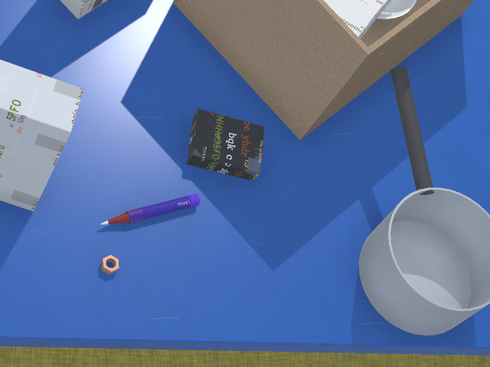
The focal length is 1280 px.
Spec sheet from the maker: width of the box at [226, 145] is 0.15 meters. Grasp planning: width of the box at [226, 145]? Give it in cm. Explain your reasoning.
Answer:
Real size ≈ 15.0 cm, as given
No estimate is needed, so the answer is 15.0 cm.
